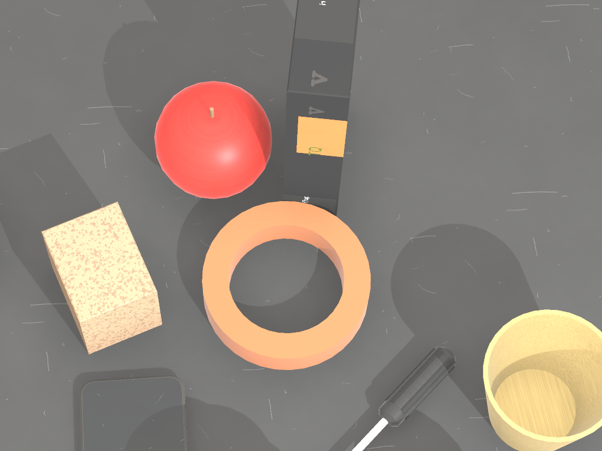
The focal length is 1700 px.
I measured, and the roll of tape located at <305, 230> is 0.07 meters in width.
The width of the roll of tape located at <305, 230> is 0.07 meters.
